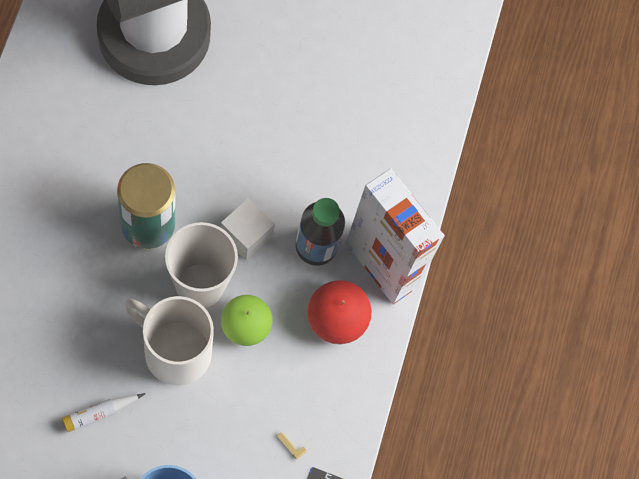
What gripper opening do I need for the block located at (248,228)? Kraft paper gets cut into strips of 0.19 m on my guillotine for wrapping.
In reality, the block located at (248,228) is 0.05 m wide.
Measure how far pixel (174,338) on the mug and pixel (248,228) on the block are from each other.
Measured in 3D, the distance from pixel (174,338) on the mug to pixel (248,228) on the block is 0.16 m.
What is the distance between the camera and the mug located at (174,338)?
Along the camera's viewing axis, the mug located at (174,338) is 1.74 m out.
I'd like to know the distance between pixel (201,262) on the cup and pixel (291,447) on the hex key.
Going straight from pixel (201,262) on the cup to pixel (291,447) on the hex key covers 0.24 m.
